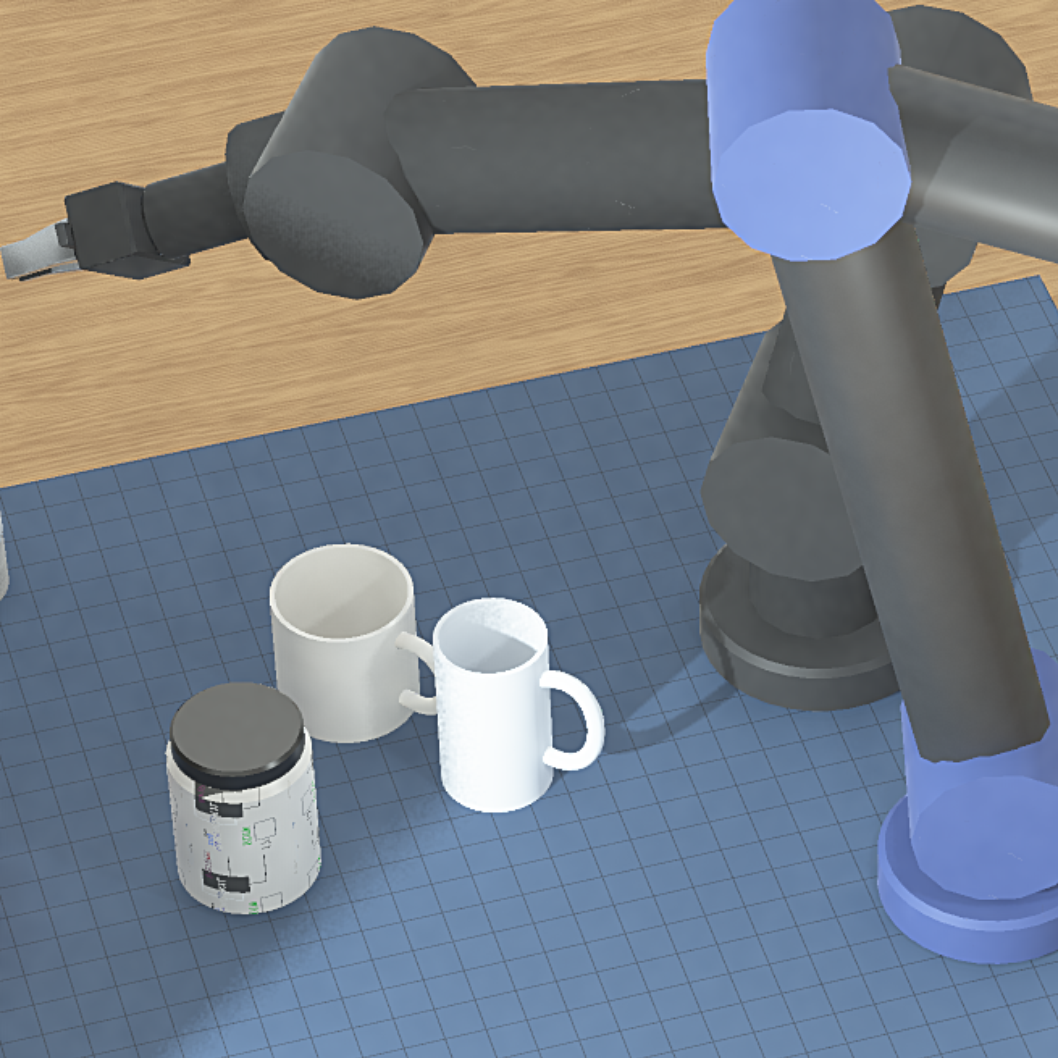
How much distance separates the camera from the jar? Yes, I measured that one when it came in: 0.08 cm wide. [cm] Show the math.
0.08 cm can't be right, so I'll go by the picture.
Physical size ≈ 8.0 cm
Endpoints: (172, 805), (313, 791)
Size in the image = √((313 - 172)² + (805 - 791)²) = 142 px
Focal length ≈ 6190 px
Depth = focal length × physical size / size in the image = 6190 × 8.0 / 142 = 348.7 cm
